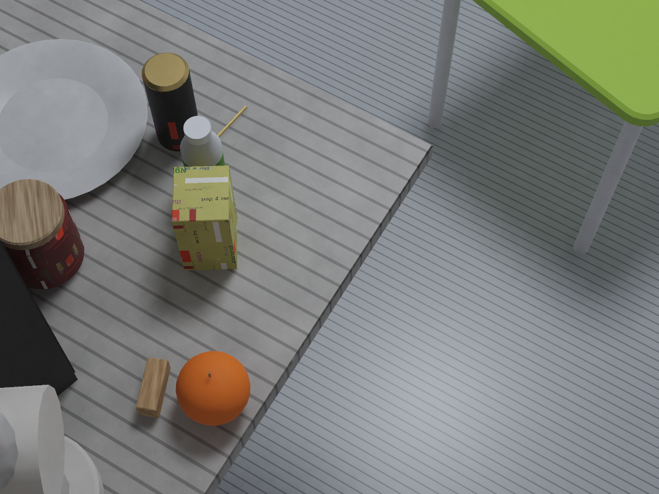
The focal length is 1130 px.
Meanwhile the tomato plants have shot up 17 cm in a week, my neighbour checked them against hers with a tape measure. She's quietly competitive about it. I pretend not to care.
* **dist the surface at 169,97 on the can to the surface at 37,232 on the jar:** 21.1 cm
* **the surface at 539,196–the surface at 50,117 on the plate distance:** 106.6 cm
